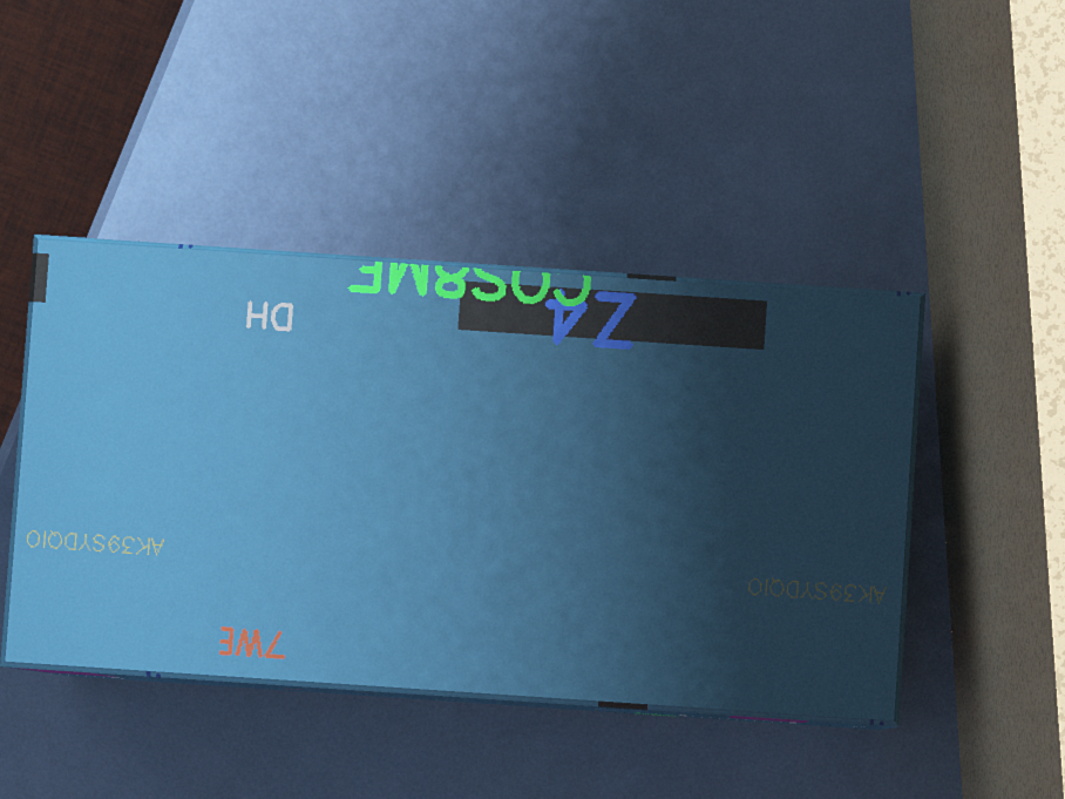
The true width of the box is 64mm.
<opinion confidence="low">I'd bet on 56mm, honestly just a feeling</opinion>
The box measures 64mm across.
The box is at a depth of 712mm.
